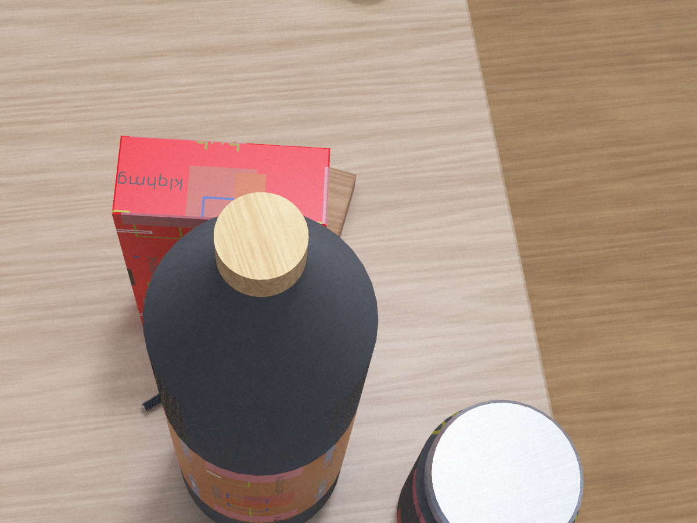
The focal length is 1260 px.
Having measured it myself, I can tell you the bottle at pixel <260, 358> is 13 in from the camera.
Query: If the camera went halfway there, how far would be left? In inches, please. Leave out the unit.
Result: 6.5
